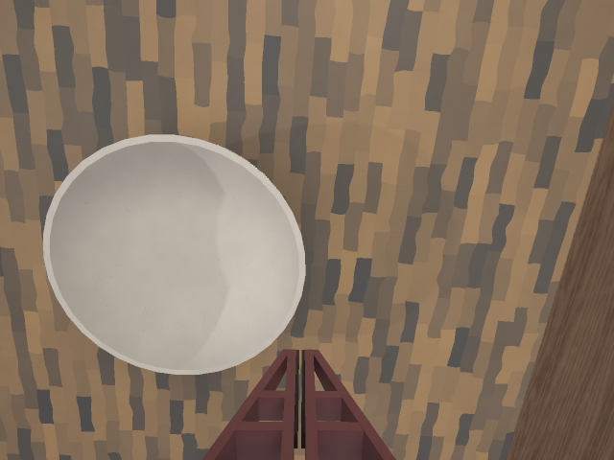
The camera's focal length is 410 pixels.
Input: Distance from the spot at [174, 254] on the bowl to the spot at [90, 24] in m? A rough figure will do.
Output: 0.12
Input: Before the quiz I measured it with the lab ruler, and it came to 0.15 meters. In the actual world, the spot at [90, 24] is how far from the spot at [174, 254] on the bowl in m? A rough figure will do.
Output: 0.15
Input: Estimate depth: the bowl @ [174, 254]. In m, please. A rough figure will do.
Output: 0.28
